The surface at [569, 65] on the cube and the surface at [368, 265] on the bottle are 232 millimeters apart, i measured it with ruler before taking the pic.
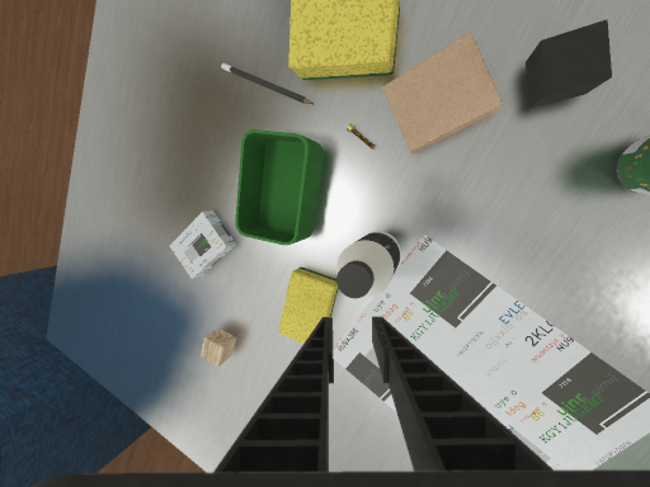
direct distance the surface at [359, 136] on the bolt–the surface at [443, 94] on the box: 95 millimeters.
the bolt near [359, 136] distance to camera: 343 millimeters.
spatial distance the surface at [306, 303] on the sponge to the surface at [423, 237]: 165 millimeters.
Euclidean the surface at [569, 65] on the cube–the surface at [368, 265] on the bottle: 232 millimeters.
